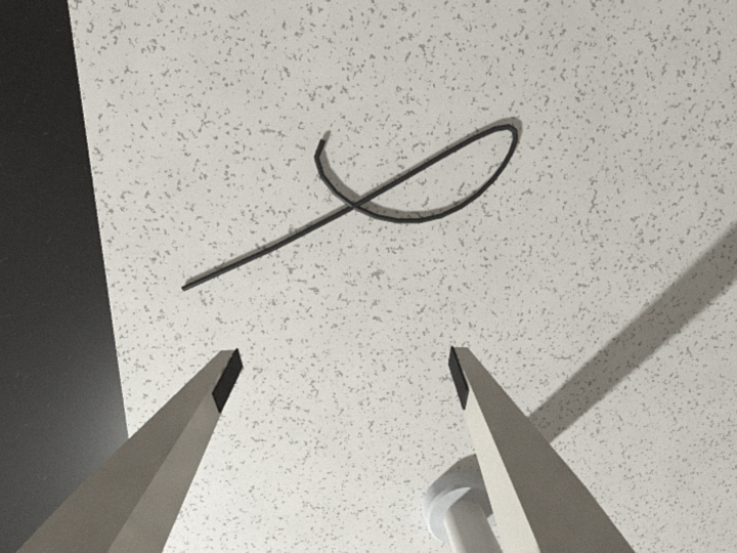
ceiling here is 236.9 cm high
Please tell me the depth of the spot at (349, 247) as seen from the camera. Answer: about 30.3 cm
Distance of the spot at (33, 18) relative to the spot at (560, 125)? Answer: about 126 cm
